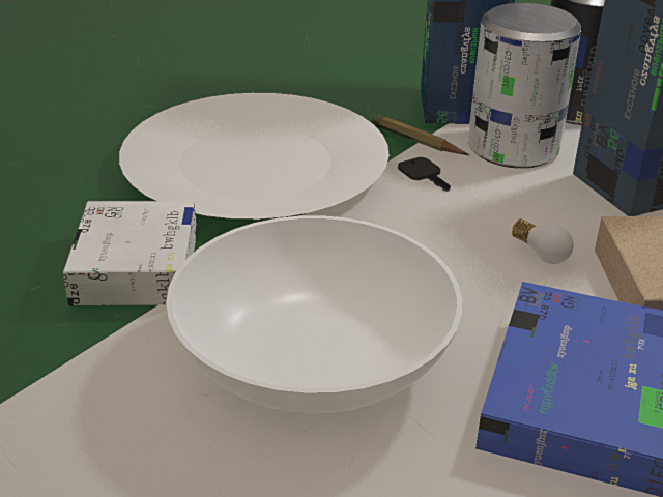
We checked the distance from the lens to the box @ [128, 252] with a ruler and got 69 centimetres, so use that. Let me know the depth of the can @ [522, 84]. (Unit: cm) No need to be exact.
The depth is 82 centimetres.
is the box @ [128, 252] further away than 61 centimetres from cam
yes
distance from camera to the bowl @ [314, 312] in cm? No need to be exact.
Depth: 68 centimetres.
